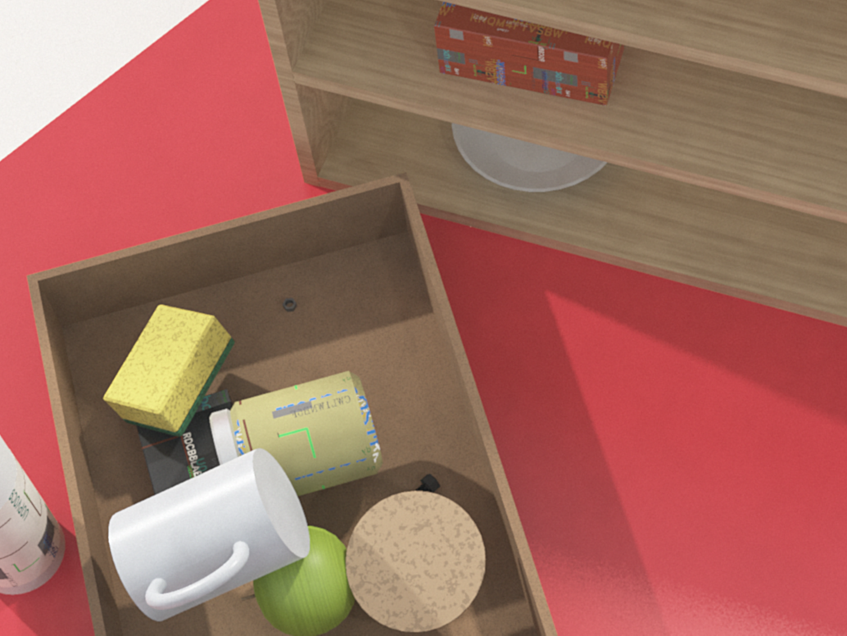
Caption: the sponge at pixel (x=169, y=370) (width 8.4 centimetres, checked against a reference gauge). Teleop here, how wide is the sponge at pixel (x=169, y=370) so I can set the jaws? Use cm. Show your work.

Physical size ≈ 8.4 cm (from the question)
Answer: 8.4 cm
